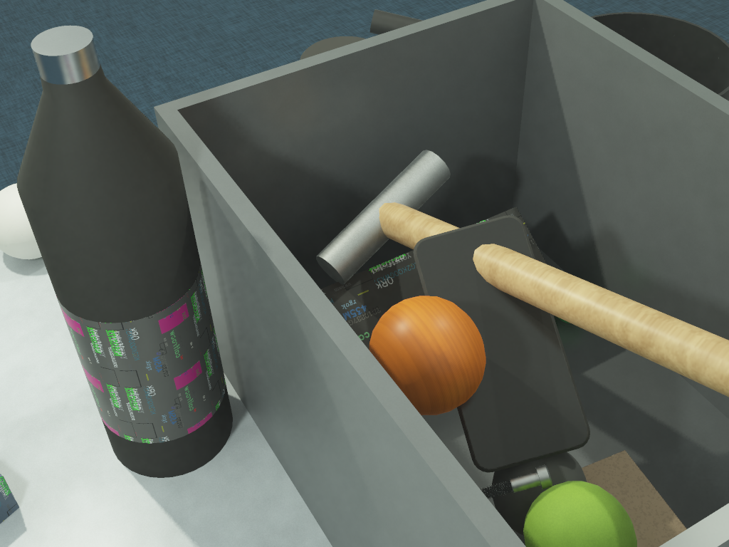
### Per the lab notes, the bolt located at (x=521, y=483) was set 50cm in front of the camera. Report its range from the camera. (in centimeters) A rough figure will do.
50cm

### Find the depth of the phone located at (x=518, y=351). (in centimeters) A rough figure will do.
around 54cm

